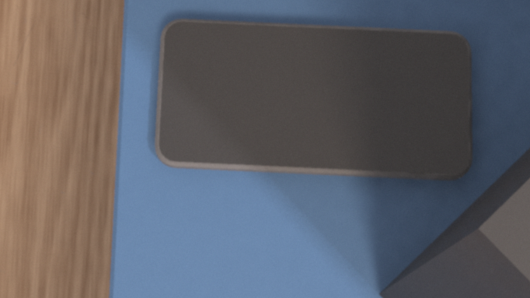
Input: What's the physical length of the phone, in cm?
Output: Approximately 15.4 centimetres.
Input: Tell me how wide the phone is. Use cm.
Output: Approximately 7.5 centimetres.
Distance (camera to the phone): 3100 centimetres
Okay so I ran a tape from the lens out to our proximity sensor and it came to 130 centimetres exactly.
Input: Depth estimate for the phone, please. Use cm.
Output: I think there's been a mix-up: it looks like 64.4 centimetres, not 3100 centimetres.
